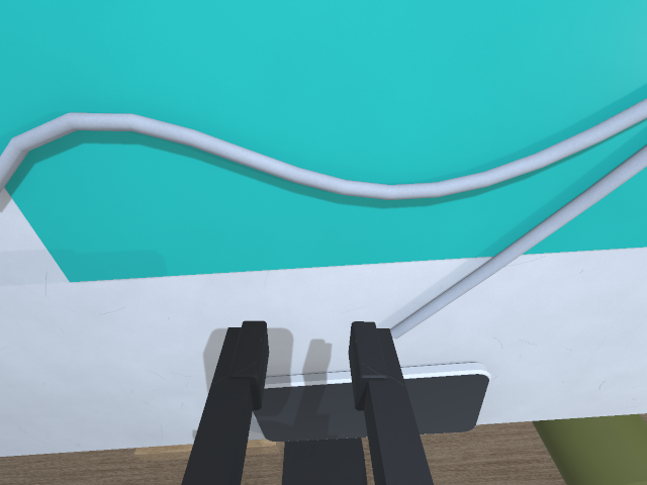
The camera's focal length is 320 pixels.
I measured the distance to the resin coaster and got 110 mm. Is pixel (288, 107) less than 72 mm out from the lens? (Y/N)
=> N
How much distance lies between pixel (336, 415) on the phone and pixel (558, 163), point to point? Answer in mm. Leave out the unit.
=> 196
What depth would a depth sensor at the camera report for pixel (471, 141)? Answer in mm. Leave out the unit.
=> 122
